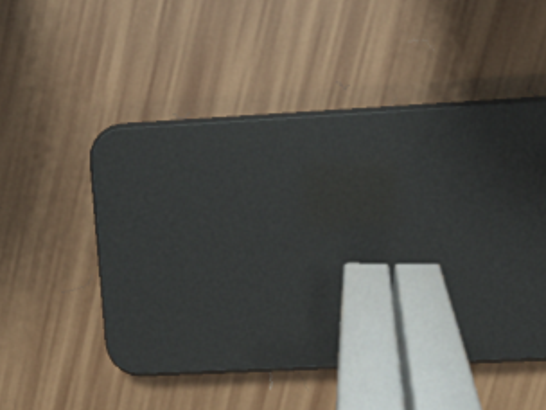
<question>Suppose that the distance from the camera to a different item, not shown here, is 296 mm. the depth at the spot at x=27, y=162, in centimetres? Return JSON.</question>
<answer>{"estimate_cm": 17.1}</answer>
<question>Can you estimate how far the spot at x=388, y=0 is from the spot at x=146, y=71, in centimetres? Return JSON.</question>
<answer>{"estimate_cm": 7.1}</answer>
